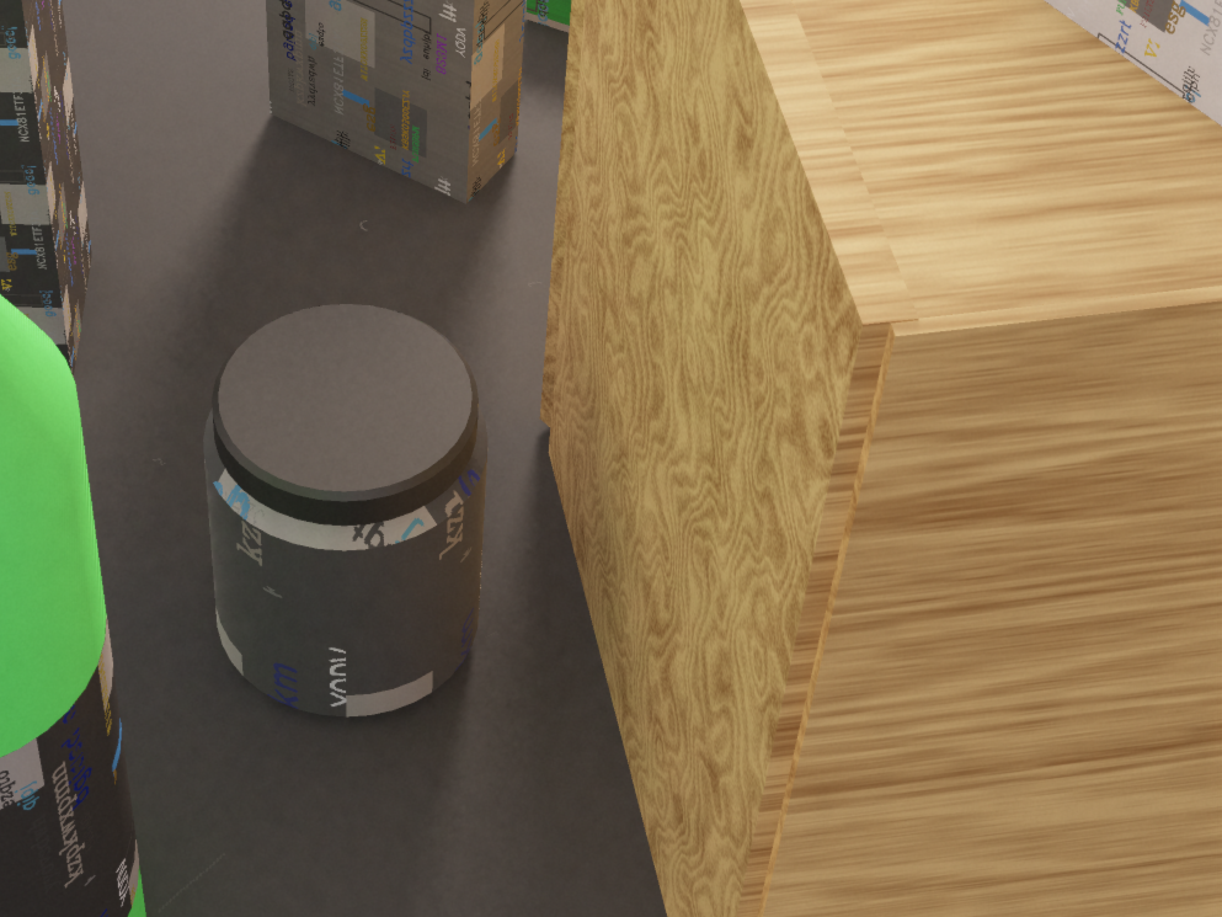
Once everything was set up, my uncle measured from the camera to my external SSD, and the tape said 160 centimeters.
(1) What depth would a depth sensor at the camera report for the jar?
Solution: 71.8 centimeters
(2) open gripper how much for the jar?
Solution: 8.2 centimeters
